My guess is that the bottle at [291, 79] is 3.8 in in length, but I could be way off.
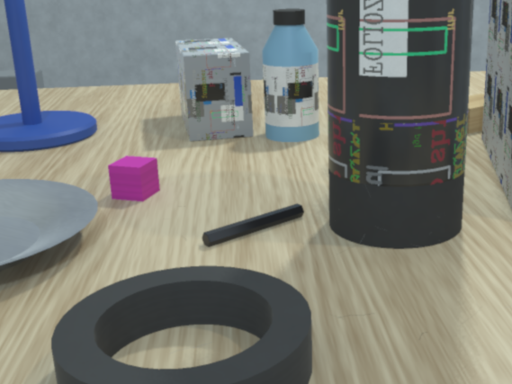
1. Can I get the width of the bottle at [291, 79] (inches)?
roughly 2 in
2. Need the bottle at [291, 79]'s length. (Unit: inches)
roughly 4.8 in
